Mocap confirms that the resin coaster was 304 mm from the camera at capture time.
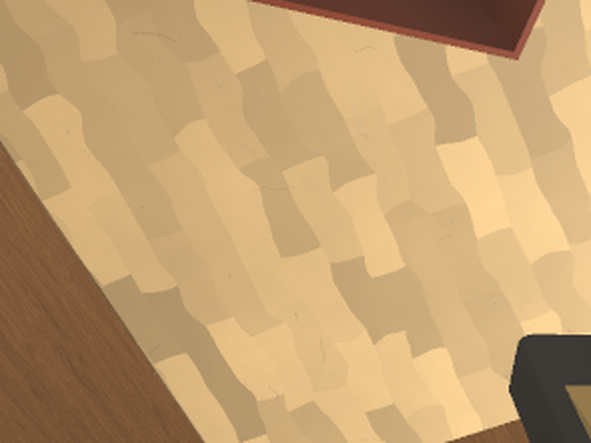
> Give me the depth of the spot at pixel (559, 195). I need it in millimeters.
Close to 439 mm.
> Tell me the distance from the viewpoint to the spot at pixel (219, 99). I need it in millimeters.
I'd estimate 391 mm.
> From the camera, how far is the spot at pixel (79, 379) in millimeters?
Approximately 1534 mm.
